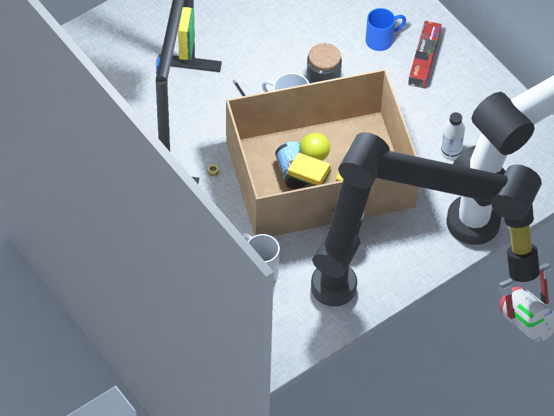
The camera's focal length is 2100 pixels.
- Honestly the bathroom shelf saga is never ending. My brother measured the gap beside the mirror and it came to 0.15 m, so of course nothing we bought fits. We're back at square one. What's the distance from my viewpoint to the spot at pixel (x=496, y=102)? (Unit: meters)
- 4.75 m.
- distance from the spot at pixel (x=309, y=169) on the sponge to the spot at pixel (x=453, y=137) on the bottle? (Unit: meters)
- 0.37 m.
